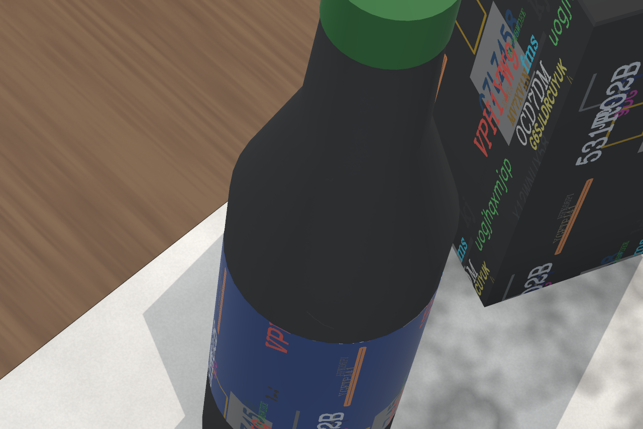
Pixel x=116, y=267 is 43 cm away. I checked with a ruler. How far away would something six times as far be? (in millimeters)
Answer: 2580 mm
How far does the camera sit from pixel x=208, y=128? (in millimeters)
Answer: 455 mm
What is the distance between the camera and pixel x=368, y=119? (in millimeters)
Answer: 286 mm
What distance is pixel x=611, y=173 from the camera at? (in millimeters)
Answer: 399 mm
